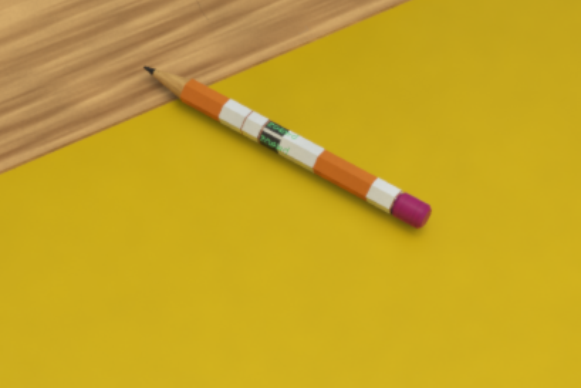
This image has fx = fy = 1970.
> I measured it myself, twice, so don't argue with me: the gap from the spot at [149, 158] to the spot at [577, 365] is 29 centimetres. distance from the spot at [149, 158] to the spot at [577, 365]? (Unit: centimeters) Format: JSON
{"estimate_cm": 29}
